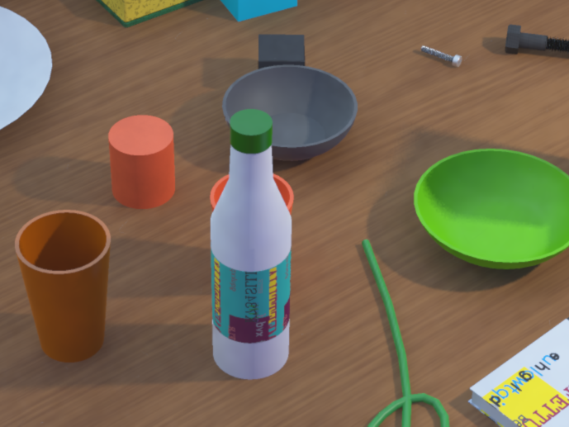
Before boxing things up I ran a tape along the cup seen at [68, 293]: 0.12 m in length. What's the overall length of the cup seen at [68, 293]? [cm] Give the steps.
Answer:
Physical size ≈ 12.0 cm, as given
No estimate is needed, so the answer is 12.0 cm.
